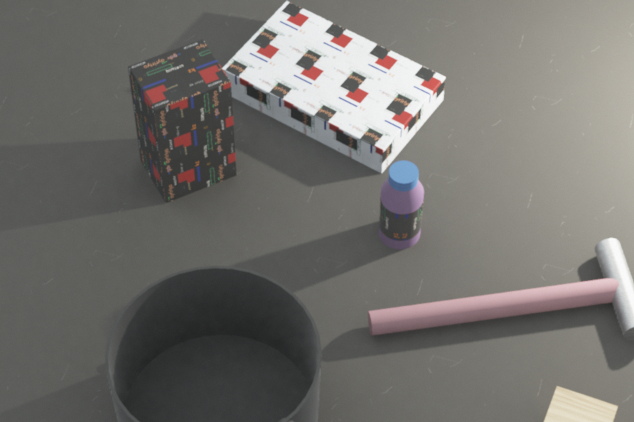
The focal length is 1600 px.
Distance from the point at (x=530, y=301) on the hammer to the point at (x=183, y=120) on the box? 0.4 m
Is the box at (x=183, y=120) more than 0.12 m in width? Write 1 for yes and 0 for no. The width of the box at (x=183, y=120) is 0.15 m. 1
